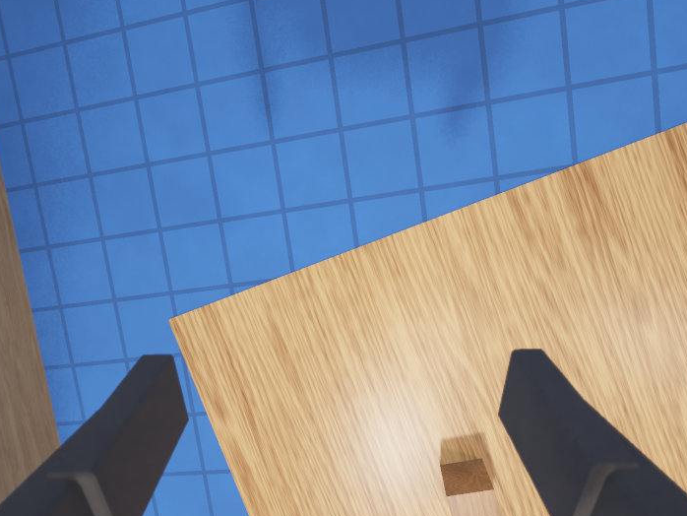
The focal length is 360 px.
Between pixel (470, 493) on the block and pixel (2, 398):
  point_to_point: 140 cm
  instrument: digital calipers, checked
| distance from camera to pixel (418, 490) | 18 cm |
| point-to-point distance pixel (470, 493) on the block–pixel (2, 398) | 140 cm |
